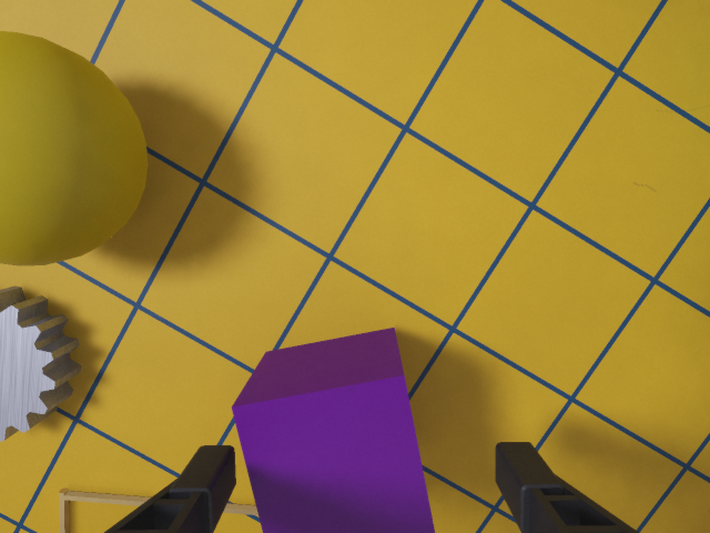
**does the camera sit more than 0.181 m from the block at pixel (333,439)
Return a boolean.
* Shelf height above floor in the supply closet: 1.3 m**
false

